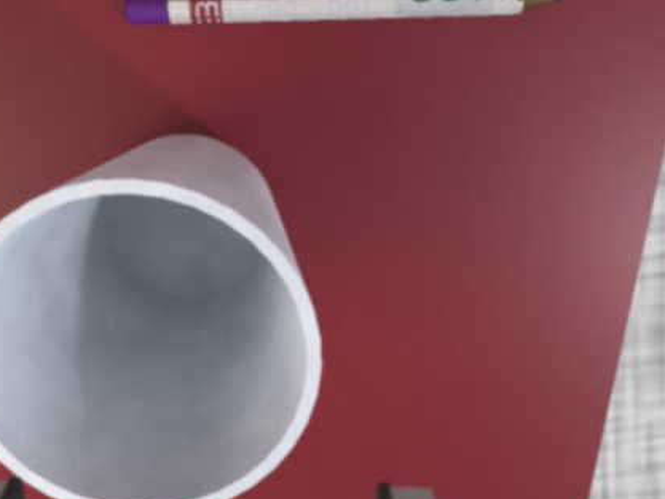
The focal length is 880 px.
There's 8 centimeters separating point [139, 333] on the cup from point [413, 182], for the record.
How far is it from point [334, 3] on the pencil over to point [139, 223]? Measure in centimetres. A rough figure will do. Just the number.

7

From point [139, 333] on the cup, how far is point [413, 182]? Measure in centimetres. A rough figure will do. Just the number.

8

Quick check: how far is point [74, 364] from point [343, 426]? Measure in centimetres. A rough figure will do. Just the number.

9

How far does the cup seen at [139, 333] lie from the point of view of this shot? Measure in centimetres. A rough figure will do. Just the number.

21

